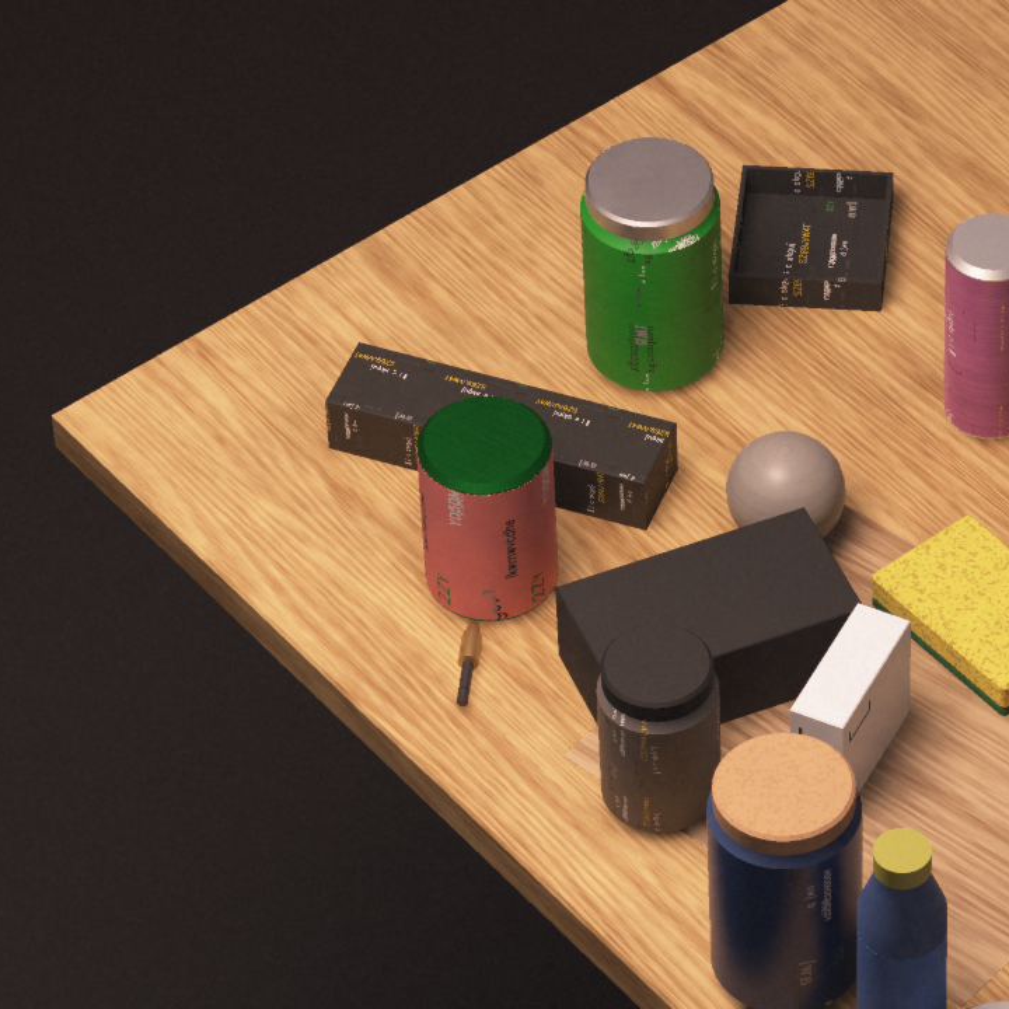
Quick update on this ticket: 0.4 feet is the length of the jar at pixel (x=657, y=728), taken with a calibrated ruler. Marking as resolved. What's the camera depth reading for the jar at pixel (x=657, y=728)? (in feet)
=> 12.2 feet
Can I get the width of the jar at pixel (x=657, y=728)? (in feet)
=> 0.2 feet
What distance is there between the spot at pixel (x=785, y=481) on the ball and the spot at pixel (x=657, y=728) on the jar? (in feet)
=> 0.8 feet
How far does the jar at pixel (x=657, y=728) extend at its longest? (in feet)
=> 0.4 feet
